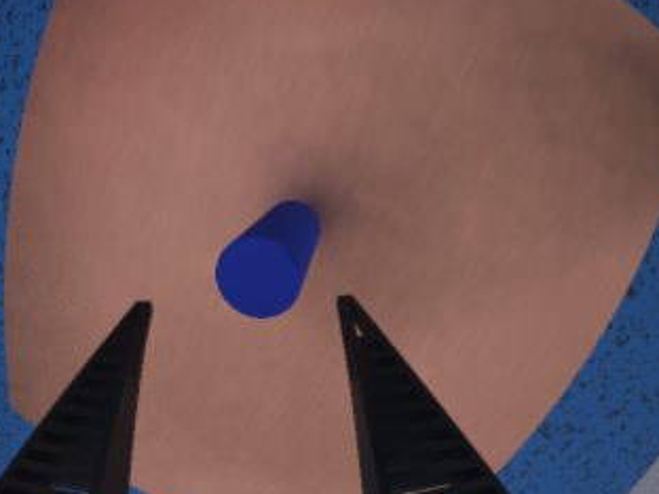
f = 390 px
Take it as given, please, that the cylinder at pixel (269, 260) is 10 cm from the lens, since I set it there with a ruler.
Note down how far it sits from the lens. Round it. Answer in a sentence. The cylinder at pixel (269, 260) sits 10 cm from the camera.
